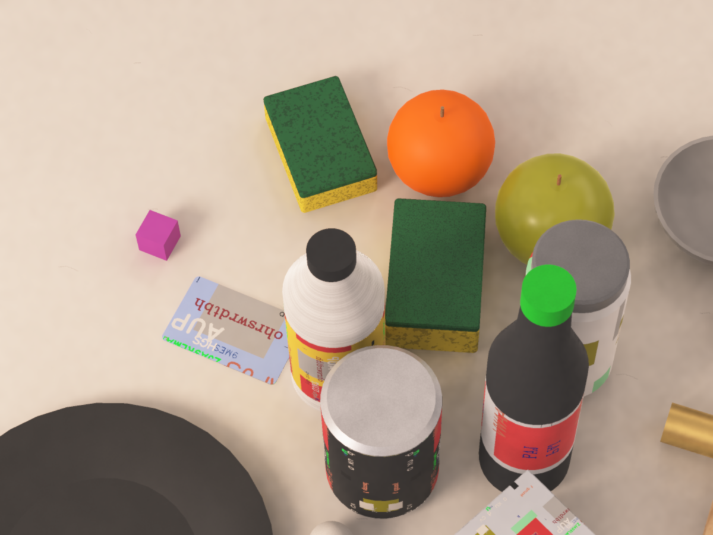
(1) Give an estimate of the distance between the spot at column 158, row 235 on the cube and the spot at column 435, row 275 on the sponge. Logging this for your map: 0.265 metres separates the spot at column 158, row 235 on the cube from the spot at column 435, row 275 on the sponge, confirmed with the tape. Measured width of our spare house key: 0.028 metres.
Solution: The straight-line distance between the spot at column 158, row 235 on the cube and the spot at column 435, row 275 on the sponge is 0.265 metres.
